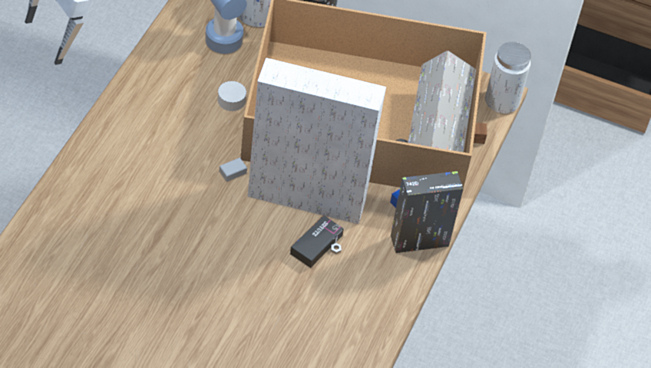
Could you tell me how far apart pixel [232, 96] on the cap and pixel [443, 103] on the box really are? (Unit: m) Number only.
0.39
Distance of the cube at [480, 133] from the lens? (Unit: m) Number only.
3.09
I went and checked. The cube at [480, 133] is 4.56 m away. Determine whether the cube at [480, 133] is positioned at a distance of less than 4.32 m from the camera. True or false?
False
